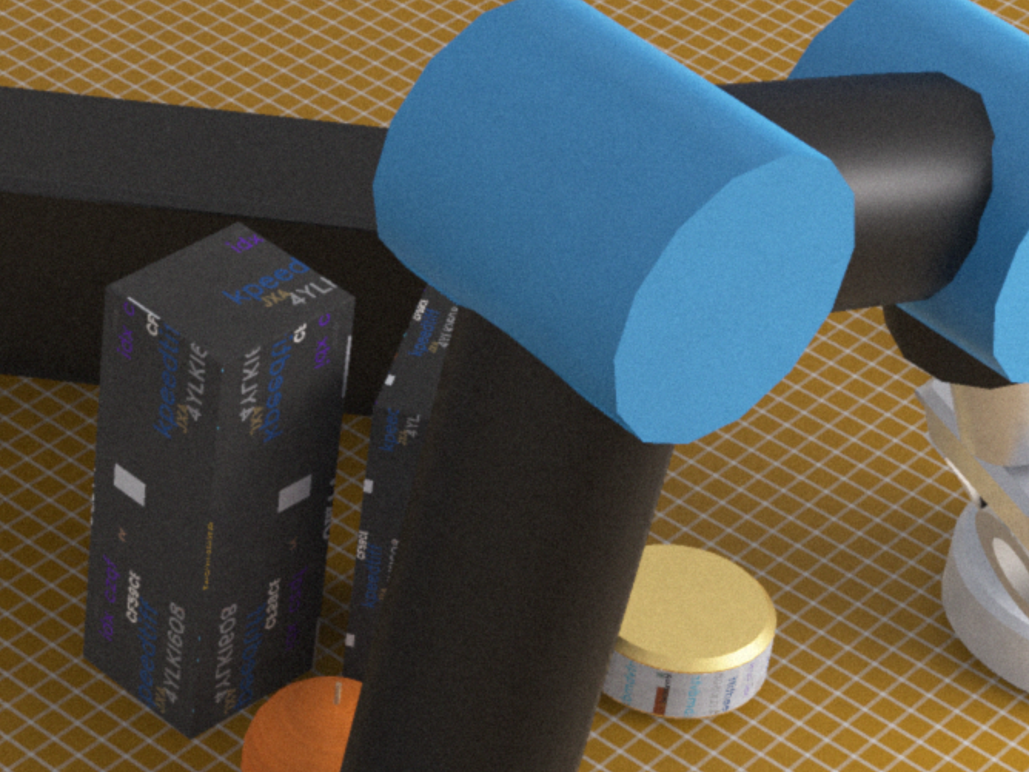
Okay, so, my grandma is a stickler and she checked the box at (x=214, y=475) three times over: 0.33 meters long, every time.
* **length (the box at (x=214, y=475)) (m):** 0.33
